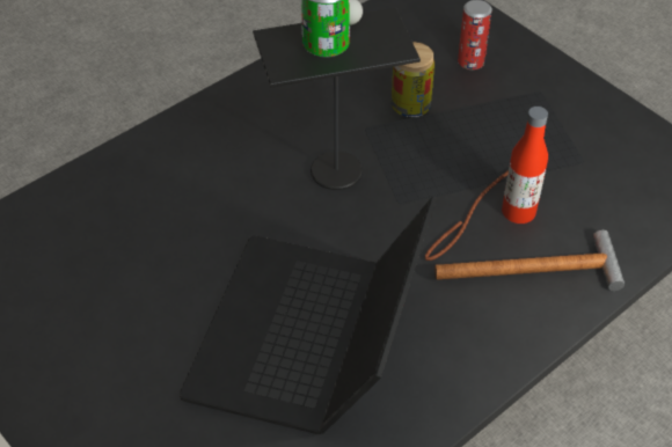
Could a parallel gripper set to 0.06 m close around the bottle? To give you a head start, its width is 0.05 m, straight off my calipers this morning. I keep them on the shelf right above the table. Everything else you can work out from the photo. yes
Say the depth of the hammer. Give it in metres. 1.47 m
